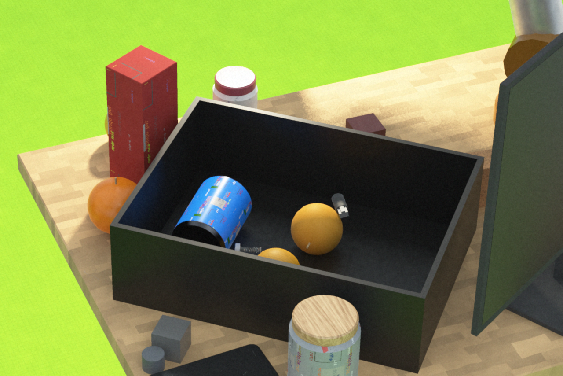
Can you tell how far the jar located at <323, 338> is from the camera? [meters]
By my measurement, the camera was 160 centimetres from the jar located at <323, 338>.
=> 1.6
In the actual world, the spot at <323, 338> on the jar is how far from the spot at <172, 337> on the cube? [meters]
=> 0.16
